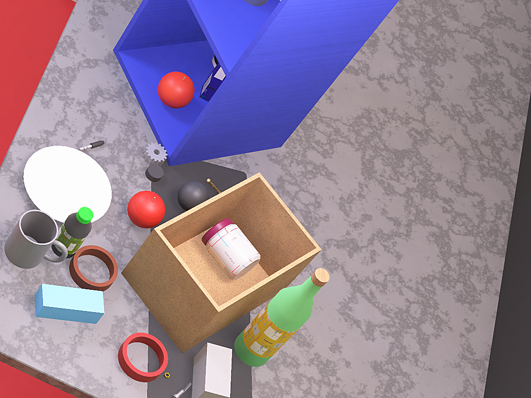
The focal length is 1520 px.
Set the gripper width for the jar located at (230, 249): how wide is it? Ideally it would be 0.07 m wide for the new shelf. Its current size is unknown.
0.08 m
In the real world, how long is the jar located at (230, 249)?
0.11 m
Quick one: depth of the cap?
3.15 m
